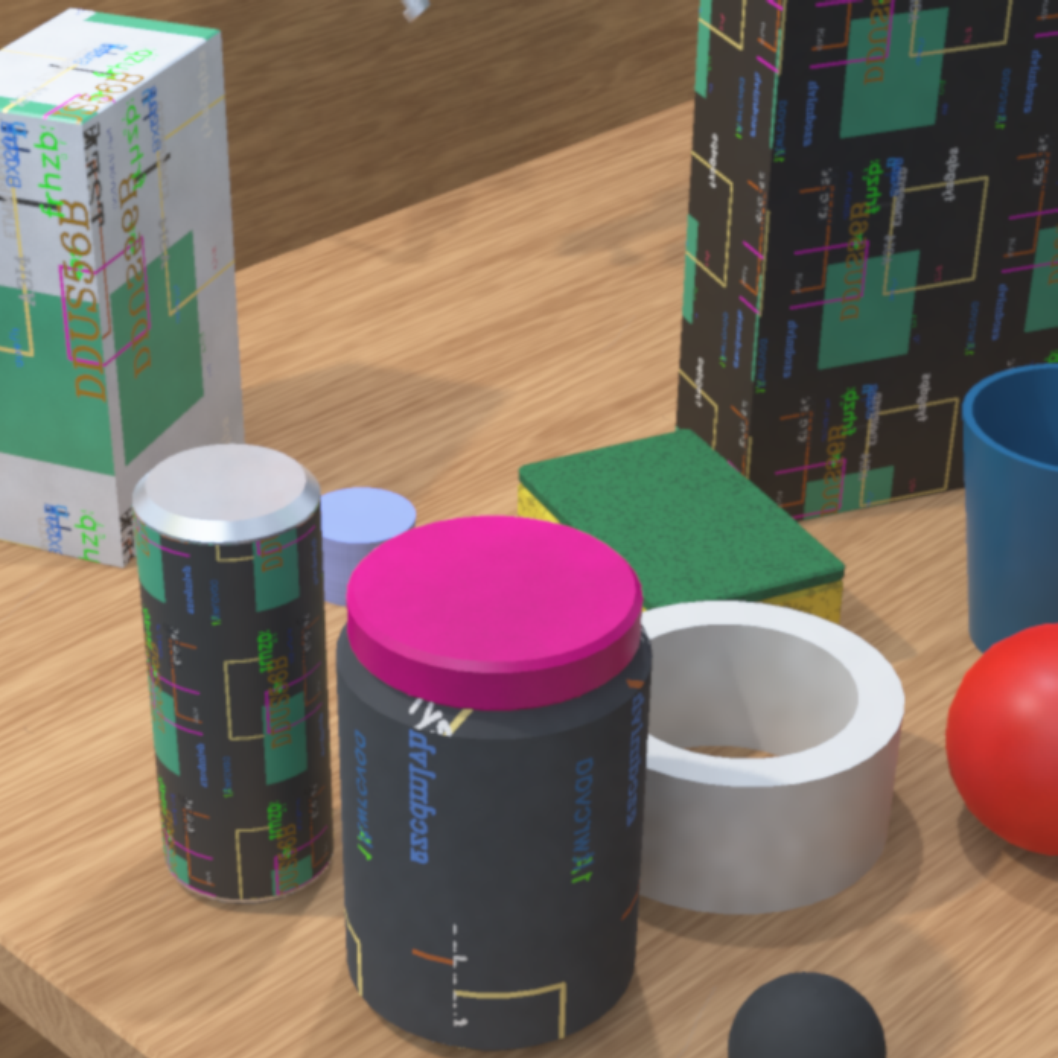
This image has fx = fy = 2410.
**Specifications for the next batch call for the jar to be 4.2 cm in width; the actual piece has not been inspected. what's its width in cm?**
8.3 cm

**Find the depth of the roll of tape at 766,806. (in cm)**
70.9 cm

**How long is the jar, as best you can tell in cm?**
14.8 cm

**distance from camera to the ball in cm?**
63 cm

